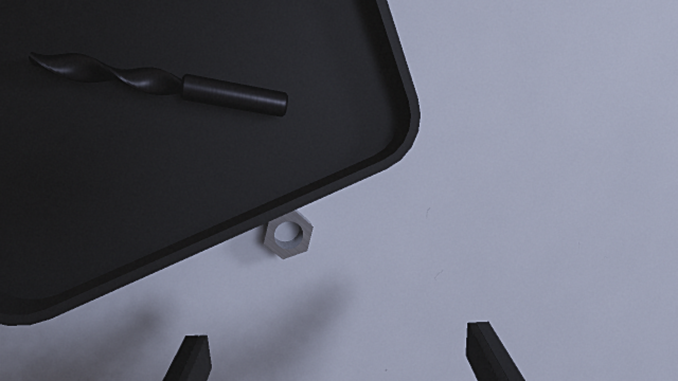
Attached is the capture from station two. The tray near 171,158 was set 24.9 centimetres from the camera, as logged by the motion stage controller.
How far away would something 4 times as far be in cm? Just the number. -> 99.6
